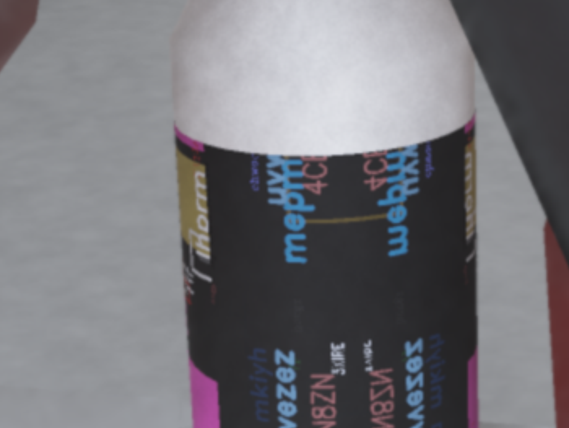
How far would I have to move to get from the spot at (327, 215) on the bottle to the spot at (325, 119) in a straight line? 20 millimetres
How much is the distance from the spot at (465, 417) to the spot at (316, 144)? 76 millimetres
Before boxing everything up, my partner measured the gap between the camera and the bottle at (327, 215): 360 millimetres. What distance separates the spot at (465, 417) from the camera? 392 millimetres
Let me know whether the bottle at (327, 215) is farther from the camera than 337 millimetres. yes
